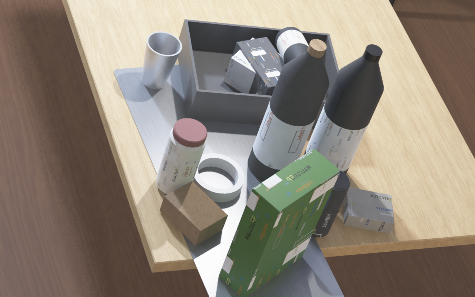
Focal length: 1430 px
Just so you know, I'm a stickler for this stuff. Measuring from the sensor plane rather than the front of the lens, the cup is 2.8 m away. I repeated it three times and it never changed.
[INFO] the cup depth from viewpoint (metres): 2.8
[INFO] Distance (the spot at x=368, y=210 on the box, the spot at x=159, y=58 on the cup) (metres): 0.5
